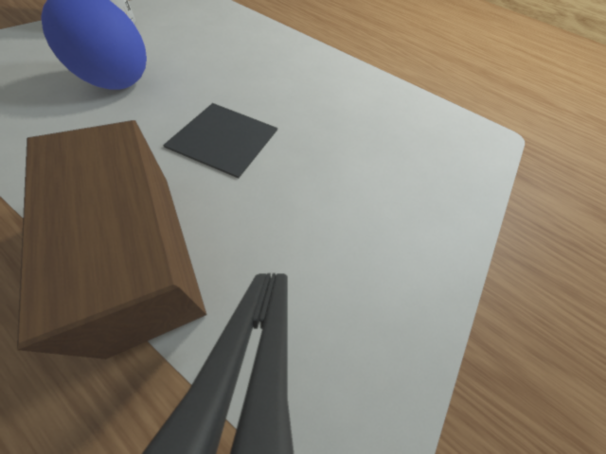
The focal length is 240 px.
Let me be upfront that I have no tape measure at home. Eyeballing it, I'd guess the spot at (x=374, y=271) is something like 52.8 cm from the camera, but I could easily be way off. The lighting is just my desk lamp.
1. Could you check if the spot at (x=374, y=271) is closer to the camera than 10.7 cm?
nope
